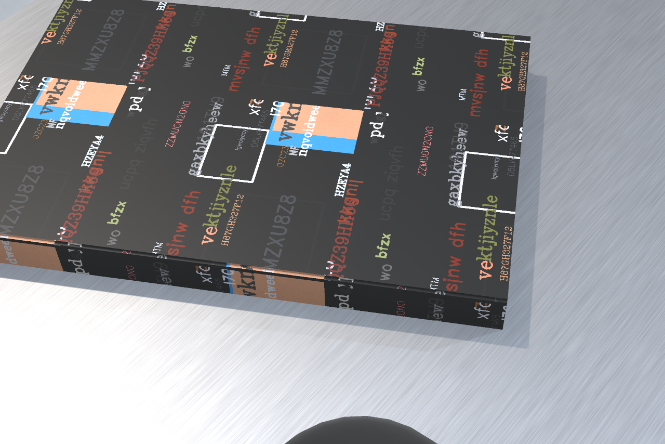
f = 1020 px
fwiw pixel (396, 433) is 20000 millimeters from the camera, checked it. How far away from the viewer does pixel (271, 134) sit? Approximately 403 millimeters.
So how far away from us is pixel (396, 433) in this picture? Roughly 266 millimeters. The 20000 millimeters figure must have the wrong number or unit.
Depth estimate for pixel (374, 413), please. Approximately 338 millimeters.
